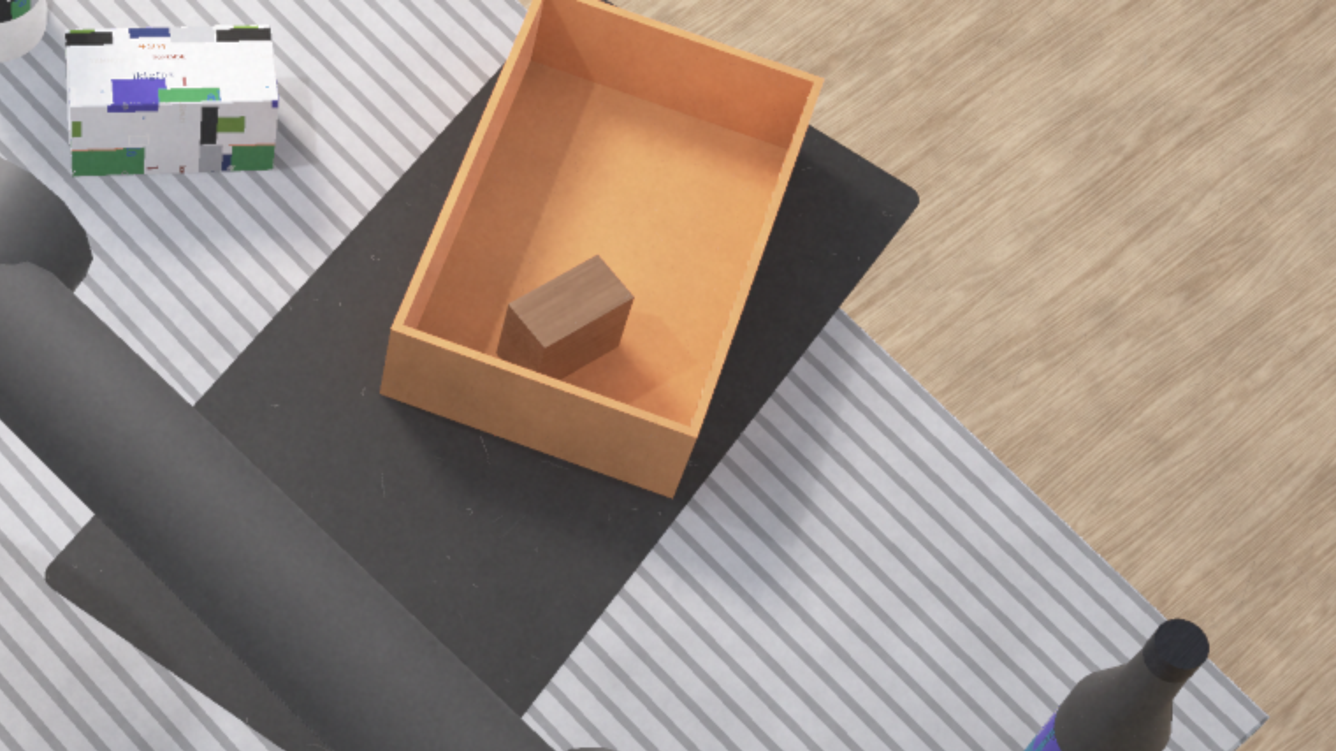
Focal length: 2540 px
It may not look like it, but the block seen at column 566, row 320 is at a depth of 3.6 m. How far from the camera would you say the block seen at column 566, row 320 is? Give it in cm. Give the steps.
Distance: about 360.0 cm (from the question)
There's nothing to calculate: the depth is 360.0 cm.
